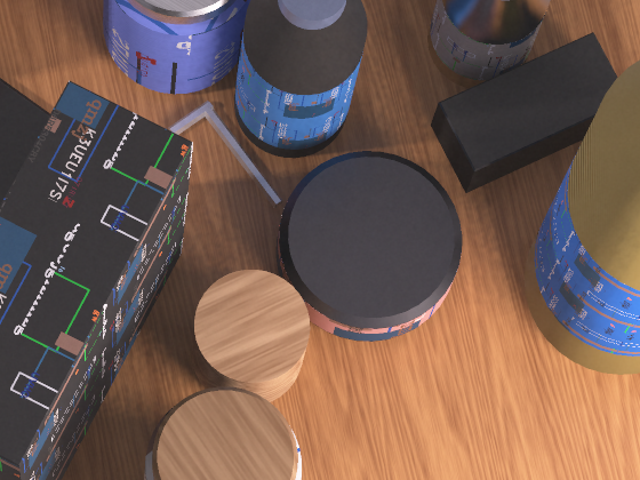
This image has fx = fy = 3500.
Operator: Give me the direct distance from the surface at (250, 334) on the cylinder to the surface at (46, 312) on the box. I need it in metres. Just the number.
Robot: 0.17
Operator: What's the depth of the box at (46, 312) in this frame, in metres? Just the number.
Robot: 1.45
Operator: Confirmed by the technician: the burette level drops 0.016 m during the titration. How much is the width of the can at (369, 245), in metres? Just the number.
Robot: 0.08
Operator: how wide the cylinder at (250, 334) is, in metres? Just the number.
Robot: 0.05
